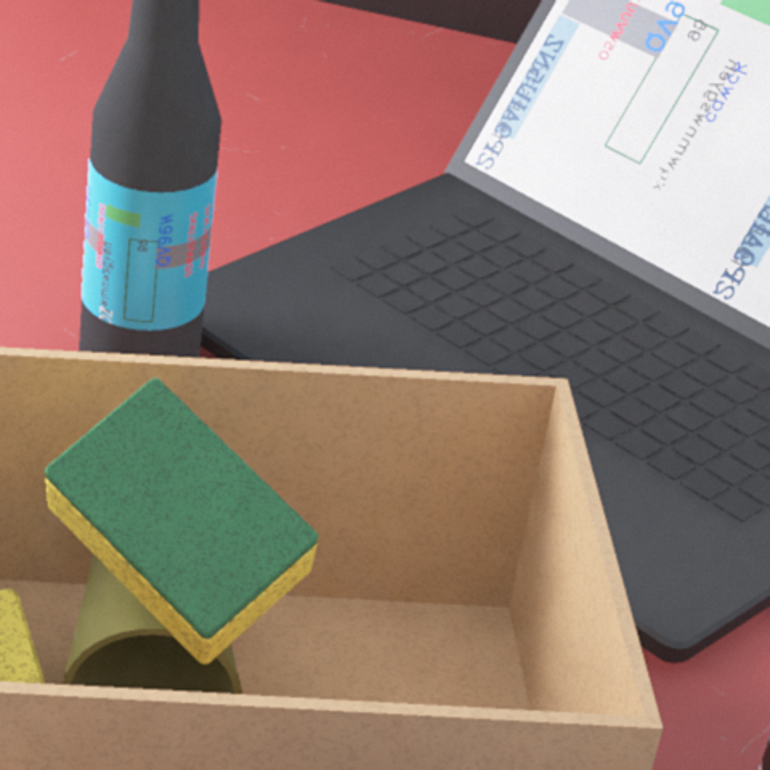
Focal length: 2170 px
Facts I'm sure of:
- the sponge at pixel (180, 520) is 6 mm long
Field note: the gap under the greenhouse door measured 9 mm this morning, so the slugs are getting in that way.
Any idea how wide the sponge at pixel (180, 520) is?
Approx. 63 mm
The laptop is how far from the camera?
Approx. 1138 mm
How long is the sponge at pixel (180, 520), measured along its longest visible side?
It looks closer to 93 mm, so I'd double-check that 6 mm.
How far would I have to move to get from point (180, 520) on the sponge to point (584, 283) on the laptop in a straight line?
Approx. 429 mm
